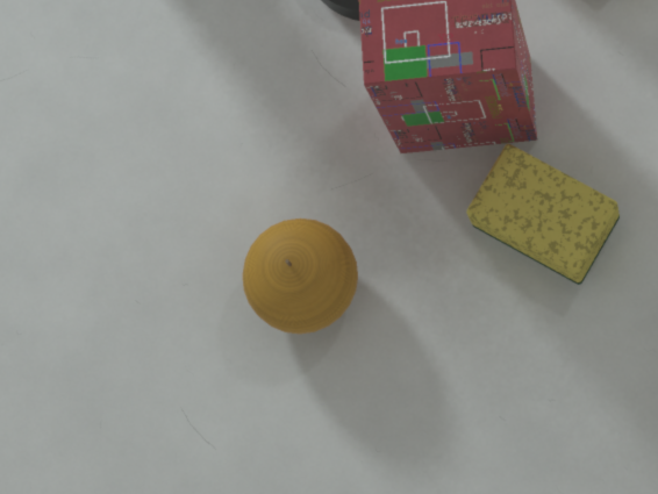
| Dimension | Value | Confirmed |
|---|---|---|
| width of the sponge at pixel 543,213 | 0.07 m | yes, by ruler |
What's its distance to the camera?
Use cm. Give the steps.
Physical span = 7.0 cm, as given
Edges: (522, 252), (564, 175)
Span in the image = √((564 − 522)² + (252 − 175)²) = 88 px
Focal length ≈ 2080 px
Distance = focal length × physical span ÷ span in the image = 2080 × 7.0 ÷ 88 = 165.5 cm
